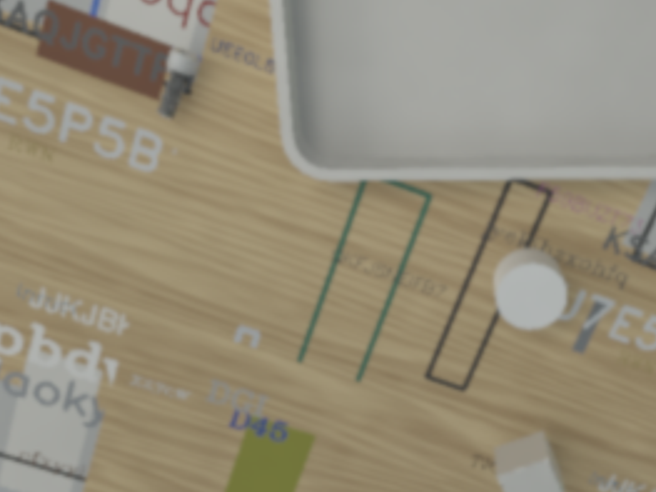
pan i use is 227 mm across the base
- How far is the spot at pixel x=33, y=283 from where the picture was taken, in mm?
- 466 mm
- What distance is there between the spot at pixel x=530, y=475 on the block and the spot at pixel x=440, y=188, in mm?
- 154 mm
